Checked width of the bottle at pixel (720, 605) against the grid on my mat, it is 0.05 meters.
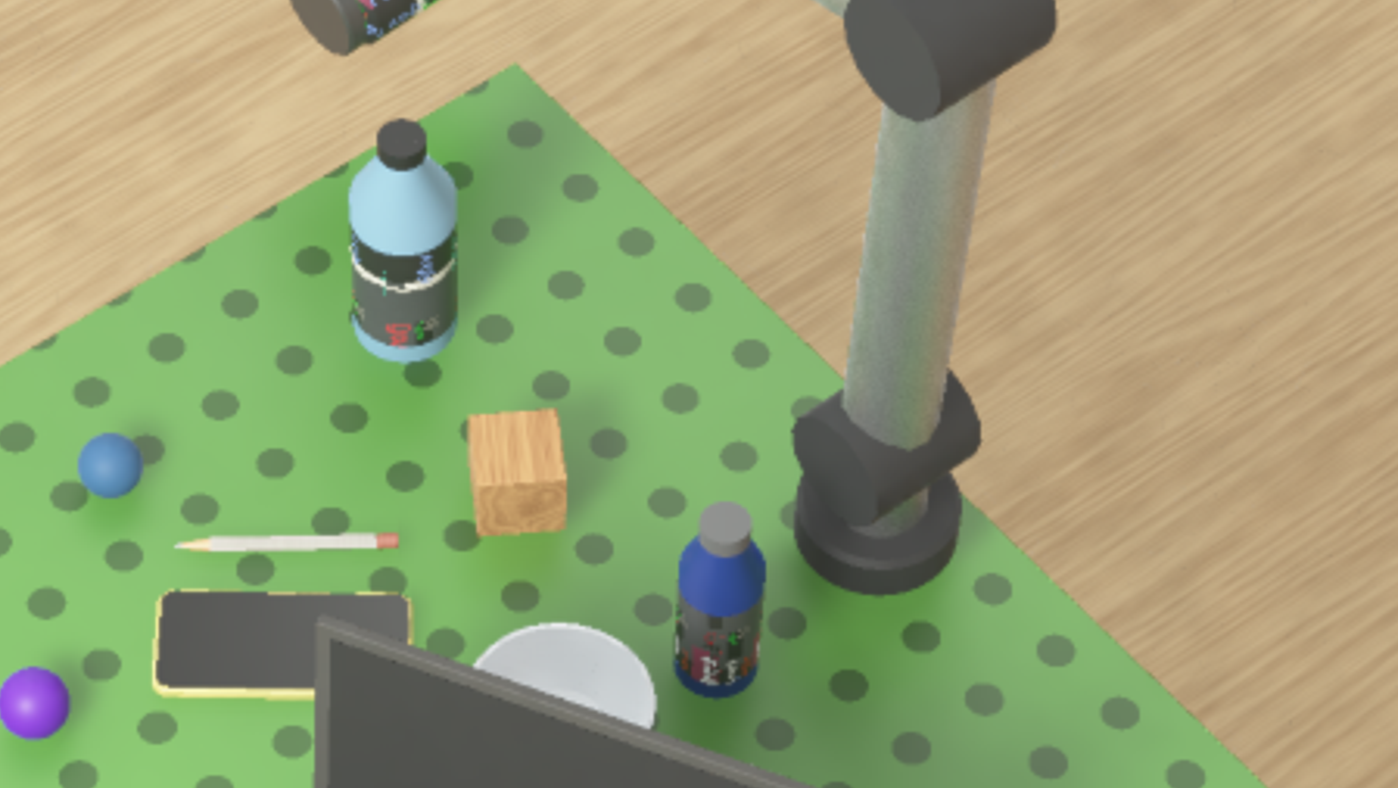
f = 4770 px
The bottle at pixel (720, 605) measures 0.05 meters across.
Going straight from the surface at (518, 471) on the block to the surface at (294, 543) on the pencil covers 0.15 meters.
